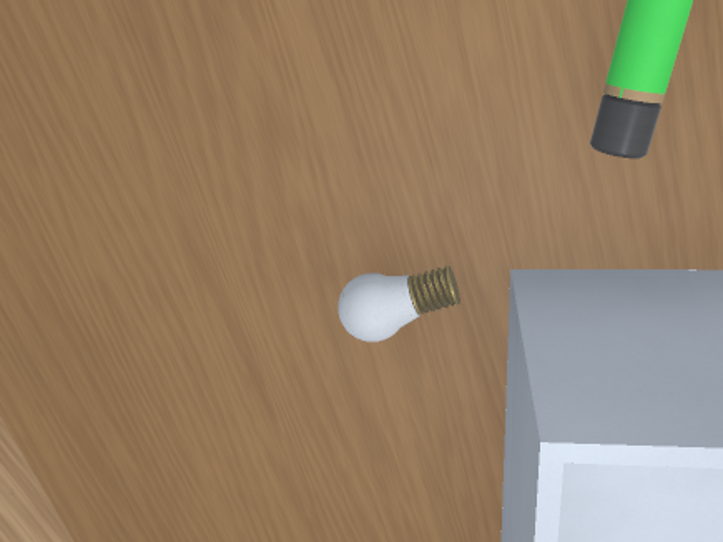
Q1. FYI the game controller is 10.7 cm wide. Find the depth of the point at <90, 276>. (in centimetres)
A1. 21.1 cm

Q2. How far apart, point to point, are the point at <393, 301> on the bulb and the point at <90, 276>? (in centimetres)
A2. 9.9 cm

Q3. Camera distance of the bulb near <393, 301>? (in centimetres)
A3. 18.1 cm

